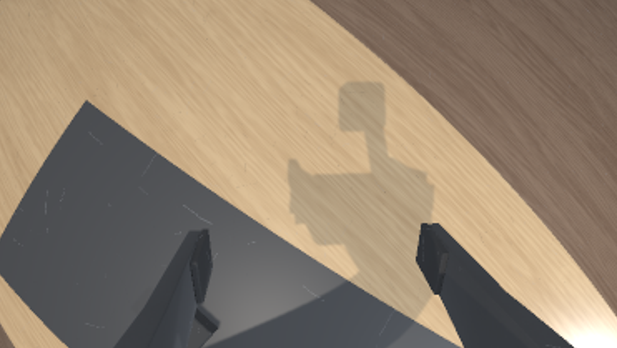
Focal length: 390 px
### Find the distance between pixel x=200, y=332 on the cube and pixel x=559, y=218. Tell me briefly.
Straight-line distance, pixel x=200, y=332 on the cube to pixel x=559, y=218: 1.215 meters.

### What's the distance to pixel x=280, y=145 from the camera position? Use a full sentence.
Pixel x=280, y=145 sits 0.41 meters from the camera.

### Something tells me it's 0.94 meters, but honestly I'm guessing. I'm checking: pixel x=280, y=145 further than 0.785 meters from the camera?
No.

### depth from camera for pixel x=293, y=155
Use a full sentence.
The camera sees pixel x=293, y=155 at a depth of 0.408 meters.

